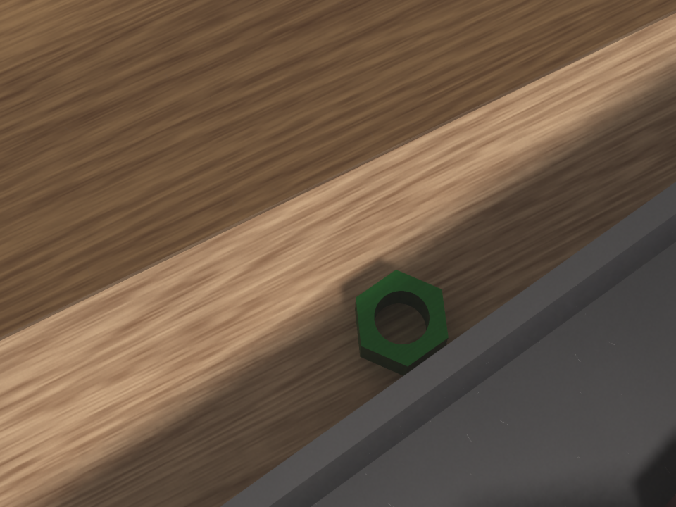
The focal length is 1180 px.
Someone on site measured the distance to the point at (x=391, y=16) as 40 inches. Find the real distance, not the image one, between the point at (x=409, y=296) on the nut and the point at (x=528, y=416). Approximately 1.8 inches
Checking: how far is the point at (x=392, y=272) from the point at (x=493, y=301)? Approximately 1.3 inches
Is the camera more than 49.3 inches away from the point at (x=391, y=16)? Nope
